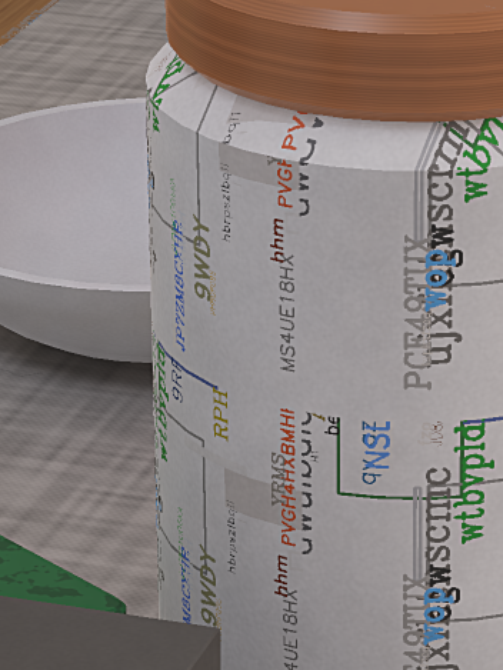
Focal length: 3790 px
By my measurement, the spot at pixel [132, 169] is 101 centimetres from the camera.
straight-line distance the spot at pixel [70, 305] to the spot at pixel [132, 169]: 12 centimetres.
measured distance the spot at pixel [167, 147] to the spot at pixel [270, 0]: 4 centimetres.
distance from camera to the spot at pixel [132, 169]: 101 centimetres.
